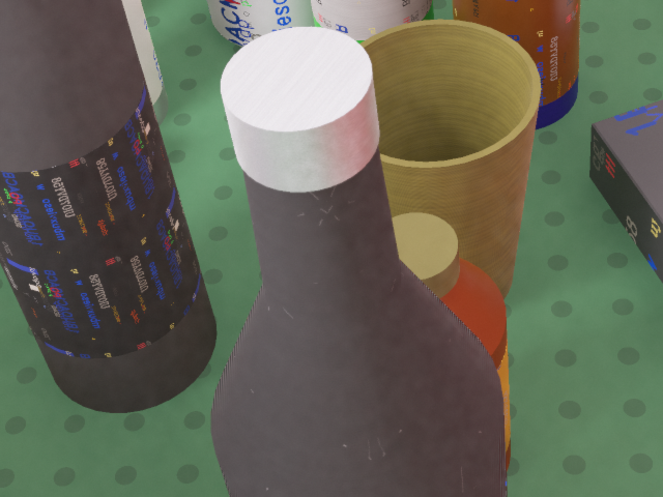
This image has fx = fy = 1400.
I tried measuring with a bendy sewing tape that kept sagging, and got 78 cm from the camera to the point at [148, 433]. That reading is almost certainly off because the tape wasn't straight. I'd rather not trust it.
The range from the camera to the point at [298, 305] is 30.6 cm.
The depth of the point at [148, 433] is 58.8 cm.
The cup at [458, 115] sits 59.4 cm from the camera.
